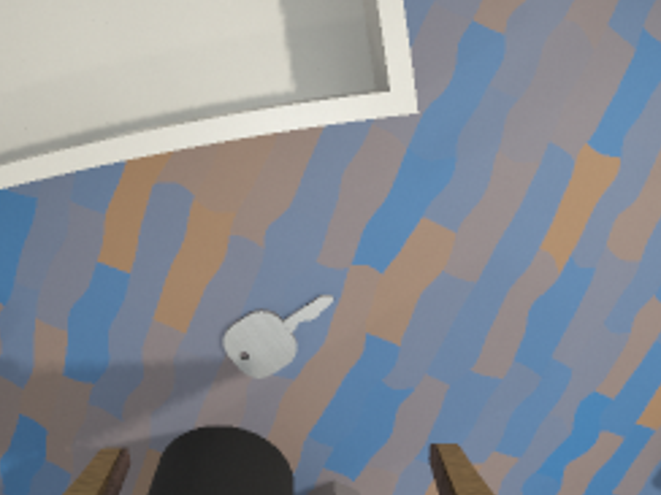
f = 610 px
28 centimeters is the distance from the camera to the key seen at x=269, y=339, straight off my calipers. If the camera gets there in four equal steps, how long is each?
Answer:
Going by the figure you gave, it's 7 centimeters.
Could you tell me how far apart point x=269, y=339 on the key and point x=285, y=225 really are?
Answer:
Straight line: 5.4 centimeters.
